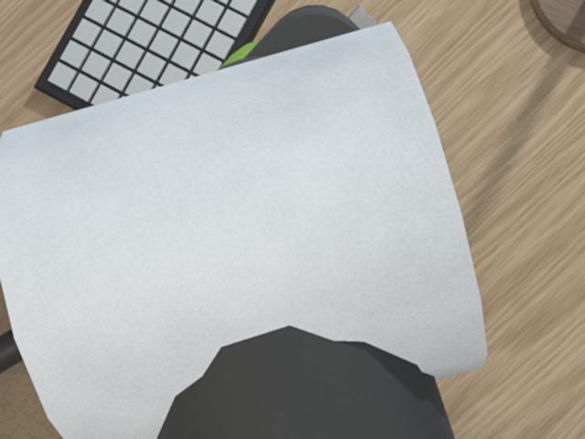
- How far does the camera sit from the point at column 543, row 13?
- The point at column 543, row 13 sits about 69.3 cm away.
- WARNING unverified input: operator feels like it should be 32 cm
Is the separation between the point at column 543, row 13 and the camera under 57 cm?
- no
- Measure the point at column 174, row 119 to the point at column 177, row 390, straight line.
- roughly 6.1 cm
